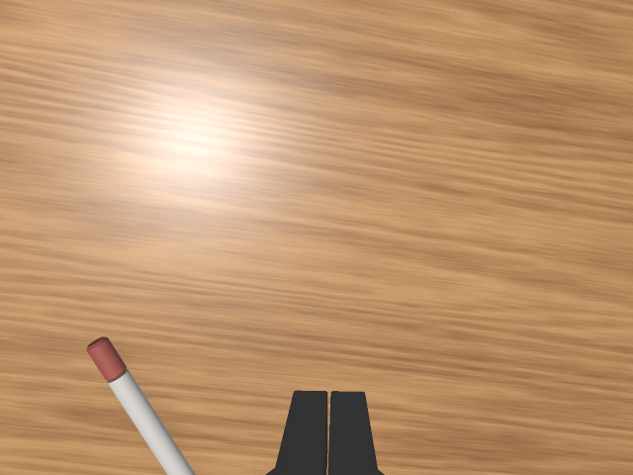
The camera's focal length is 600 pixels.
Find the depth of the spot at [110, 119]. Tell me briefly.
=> The camera depth at the spot at [110, 119] is 19.3 centimeters.
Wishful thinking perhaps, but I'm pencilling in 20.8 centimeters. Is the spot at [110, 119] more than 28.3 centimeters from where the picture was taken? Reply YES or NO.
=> NO
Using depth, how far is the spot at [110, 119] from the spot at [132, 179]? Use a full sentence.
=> A string stretched from the spot at [110, 119] to the spot at [132, 179] would measure 2 centimeters.
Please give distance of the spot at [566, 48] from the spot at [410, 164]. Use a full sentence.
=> The direct distance between the spot at [566, 48] and the spot at [410, 164] works out to 6.4 centimeters.
